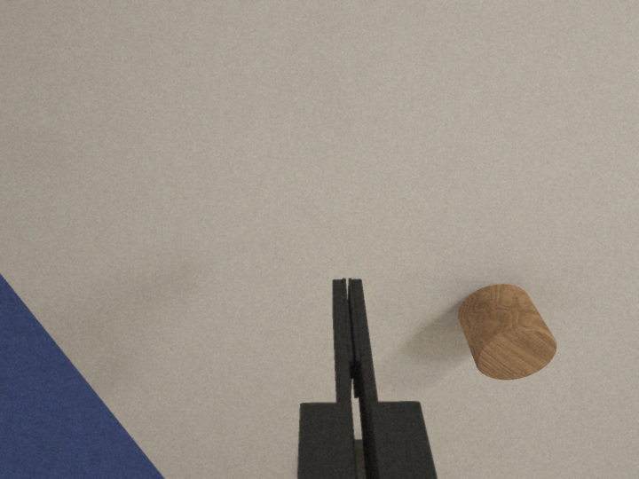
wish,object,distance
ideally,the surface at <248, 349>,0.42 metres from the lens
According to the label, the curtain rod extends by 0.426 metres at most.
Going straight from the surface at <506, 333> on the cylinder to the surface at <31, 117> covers 0.298 metres.
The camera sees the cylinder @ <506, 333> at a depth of 0.259 metres.
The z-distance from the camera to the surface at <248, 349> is 0.329 metres.
